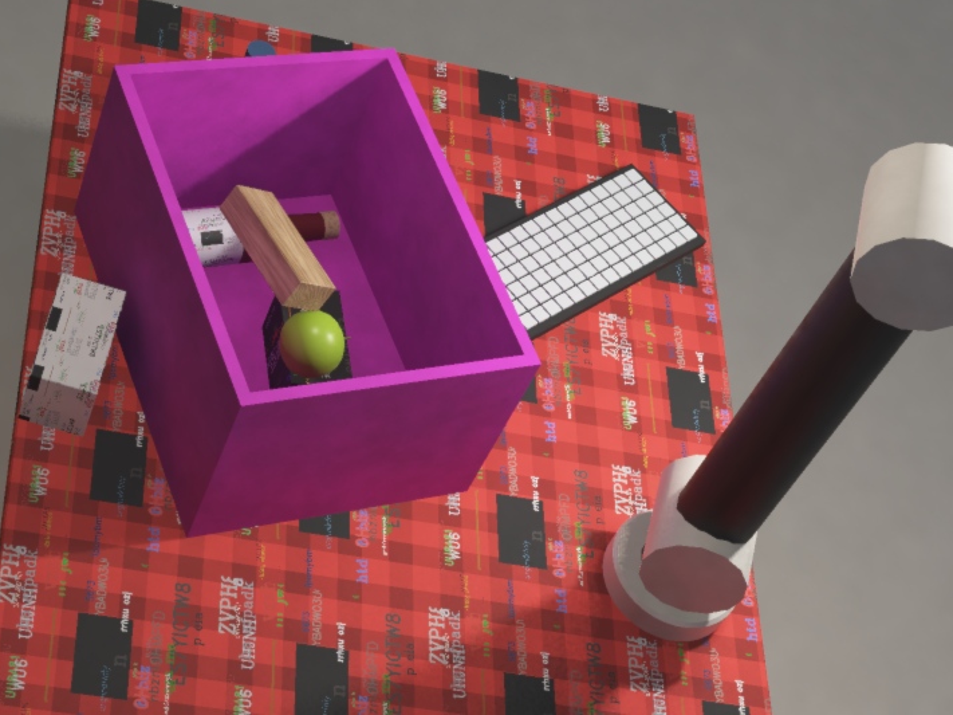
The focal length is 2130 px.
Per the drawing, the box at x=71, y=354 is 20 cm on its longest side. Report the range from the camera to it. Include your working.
True size ≈ 20.0 cm (your figure)
Opposite edges: (51, 427), (92, 281)
Size in the image = √((92 - 51)² + (427 - 281)²) = 152 px
Depth = focal length × true size / size in the image = 2130 × 20.0 / 152 = 280.3 cm
